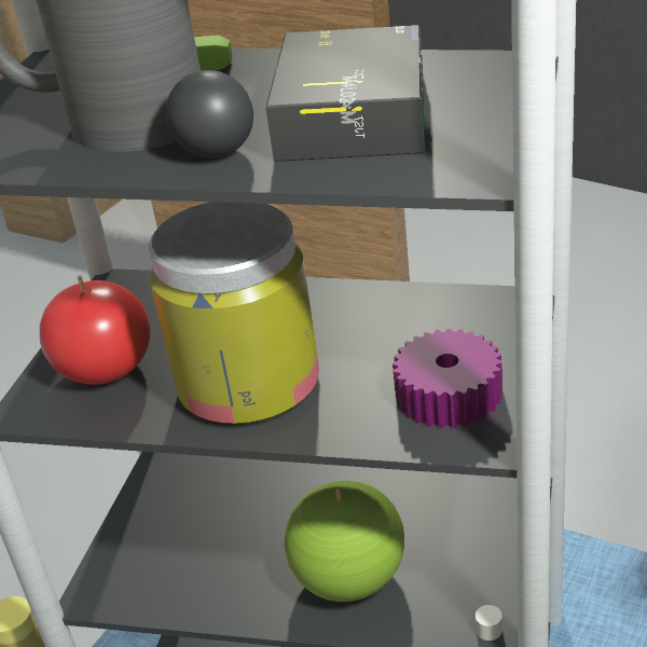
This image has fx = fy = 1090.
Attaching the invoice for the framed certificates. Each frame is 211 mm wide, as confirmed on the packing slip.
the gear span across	58 mm
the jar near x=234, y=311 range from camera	542 mm
